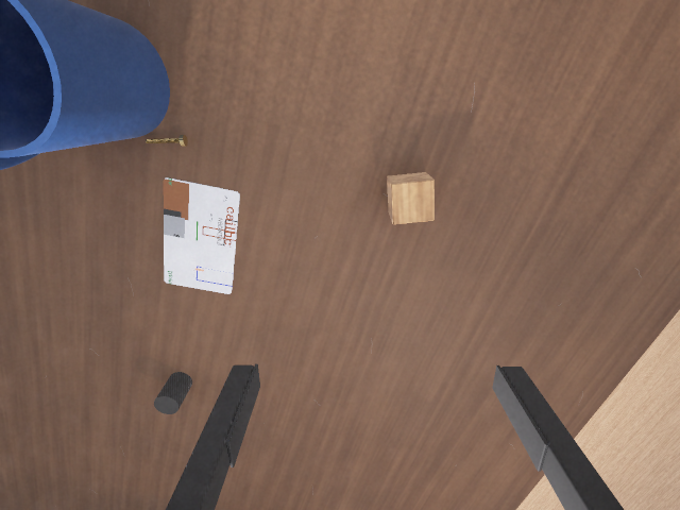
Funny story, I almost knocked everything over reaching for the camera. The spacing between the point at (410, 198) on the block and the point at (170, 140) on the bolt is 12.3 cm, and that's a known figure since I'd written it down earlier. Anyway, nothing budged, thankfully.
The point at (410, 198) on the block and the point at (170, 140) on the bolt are 12.3 cm apart.
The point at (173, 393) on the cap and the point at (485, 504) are 27 cm apart.
